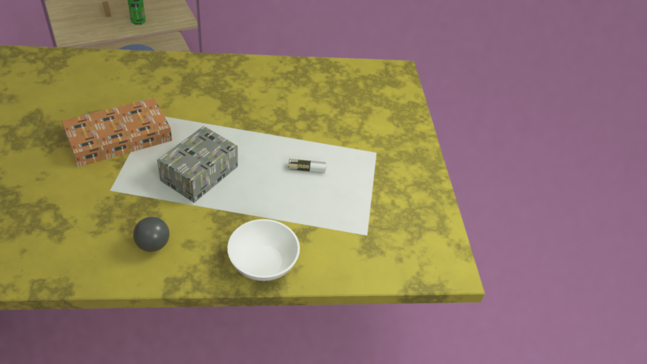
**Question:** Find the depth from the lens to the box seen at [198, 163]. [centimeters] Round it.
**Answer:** About 102 cm

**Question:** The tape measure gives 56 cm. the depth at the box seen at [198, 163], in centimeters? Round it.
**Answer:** 56 cm

